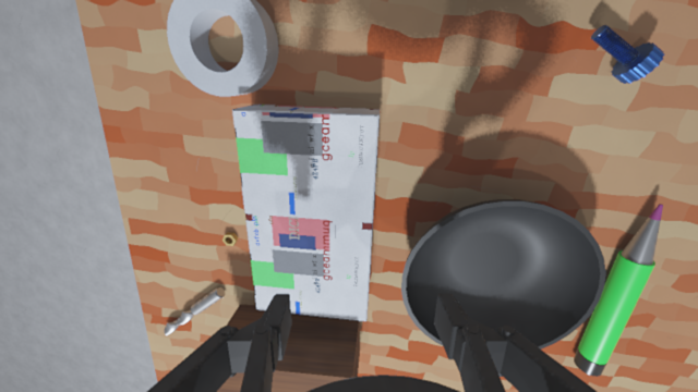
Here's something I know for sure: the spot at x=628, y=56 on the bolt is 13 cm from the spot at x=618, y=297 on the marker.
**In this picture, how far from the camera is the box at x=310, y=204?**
15.5 cm

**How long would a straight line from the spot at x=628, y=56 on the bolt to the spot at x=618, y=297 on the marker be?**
13 cm

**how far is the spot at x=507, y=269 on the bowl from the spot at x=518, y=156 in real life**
7.1 cm

